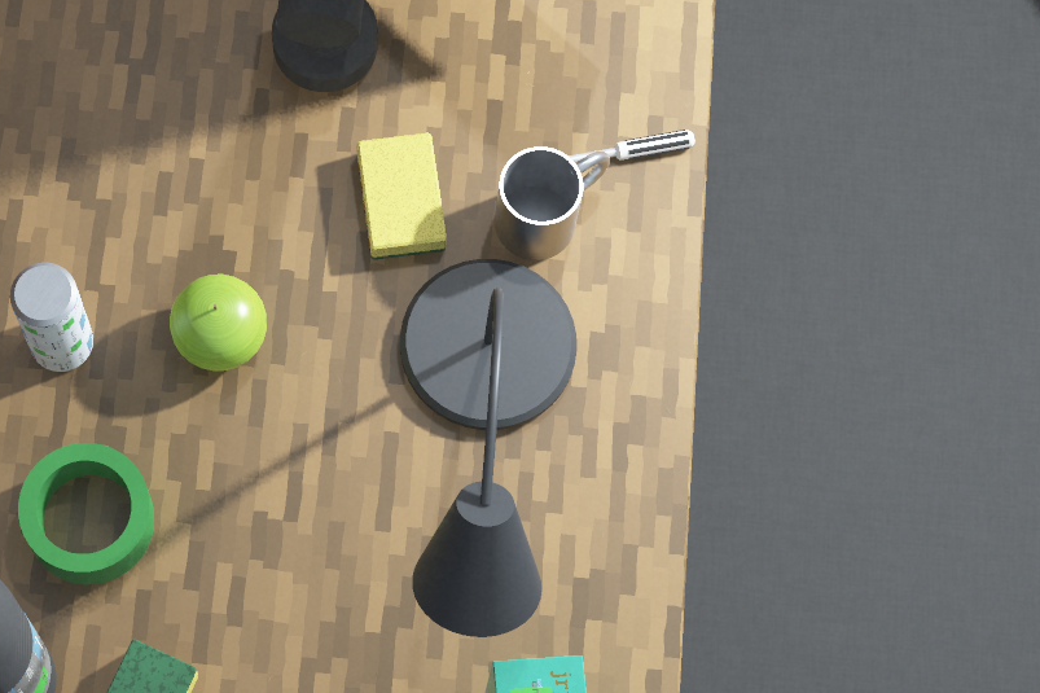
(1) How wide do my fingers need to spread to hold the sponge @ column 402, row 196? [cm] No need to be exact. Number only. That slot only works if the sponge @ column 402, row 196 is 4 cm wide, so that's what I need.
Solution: 6
